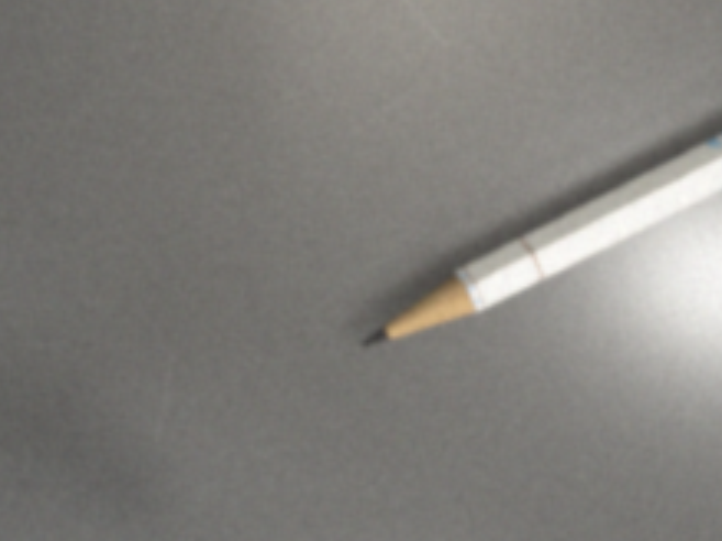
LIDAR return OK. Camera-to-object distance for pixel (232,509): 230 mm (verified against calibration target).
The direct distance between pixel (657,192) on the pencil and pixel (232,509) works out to 142 mm.
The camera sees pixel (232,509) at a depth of 230 mm.
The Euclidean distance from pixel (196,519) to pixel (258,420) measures 38 mm.
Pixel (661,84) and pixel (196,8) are 118 mm apart.
